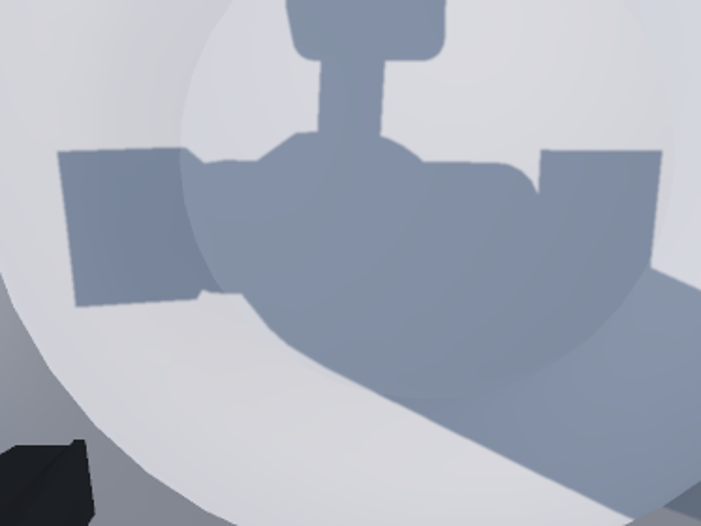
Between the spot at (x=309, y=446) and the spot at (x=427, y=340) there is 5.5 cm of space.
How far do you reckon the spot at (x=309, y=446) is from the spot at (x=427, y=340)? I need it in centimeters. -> 5.5 centimeters.
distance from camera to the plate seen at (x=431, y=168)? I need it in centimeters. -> 26 centimeters.
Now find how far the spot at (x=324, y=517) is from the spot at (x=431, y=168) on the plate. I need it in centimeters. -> 12.5 centimeters.
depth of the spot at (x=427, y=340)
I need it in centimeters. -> 27.7 centimeters.
